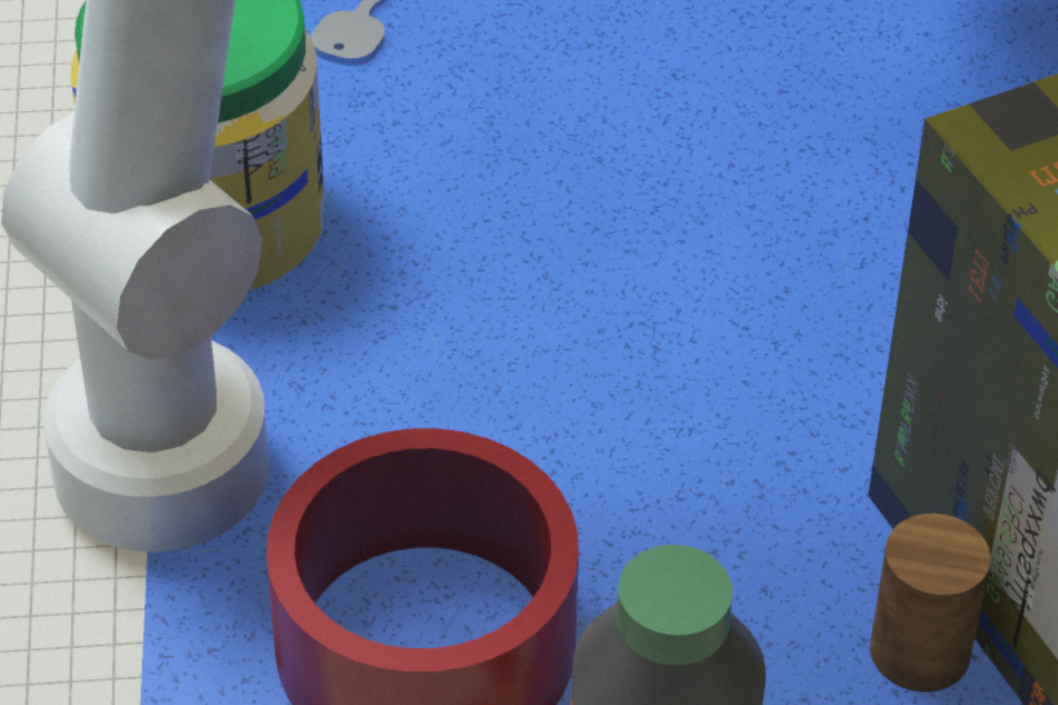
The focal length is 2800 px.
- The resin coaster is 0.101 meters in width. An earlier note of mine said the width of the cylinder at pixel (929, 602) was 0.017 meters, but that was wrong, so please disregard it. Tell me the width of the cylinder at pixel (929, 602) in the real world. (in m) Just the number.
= 0.03
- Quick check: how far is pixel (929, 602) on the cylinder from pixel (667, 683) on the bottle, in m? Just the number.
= 0.117
